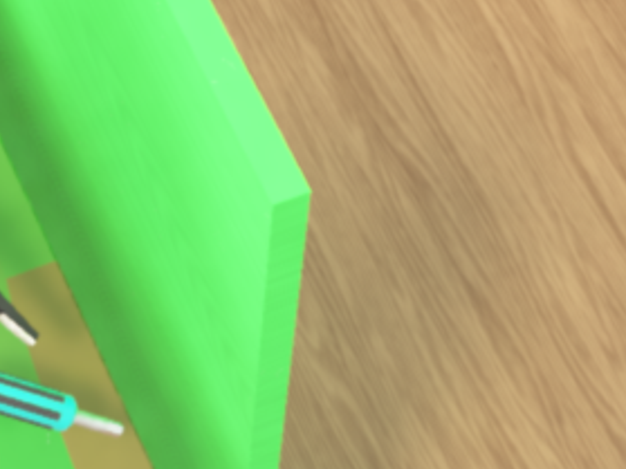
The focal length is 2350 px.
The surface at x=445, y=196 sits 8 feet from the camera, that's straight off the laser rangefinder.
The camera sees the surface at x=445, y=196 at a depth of 8 feet.
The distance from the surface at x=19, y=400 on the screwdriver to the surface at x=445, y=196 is 4 feet.
